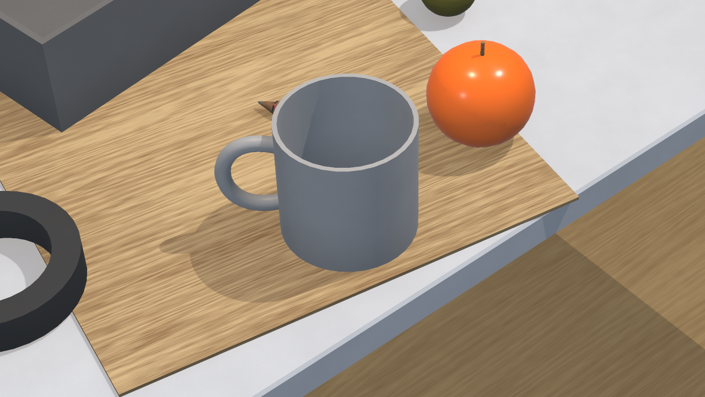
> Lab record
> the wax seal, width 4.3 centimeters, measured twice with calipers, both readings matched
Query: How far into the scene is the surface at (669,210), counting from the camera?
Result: ~200.1 centimeters.
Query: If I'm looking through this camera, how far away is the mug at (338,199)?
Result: ~85.1 centimeters.
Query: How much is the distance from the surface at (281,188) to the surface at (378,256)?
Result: ~7.1 centimeters.
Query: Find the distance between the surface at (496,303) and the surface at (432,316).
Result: ~8.5 centimeters.
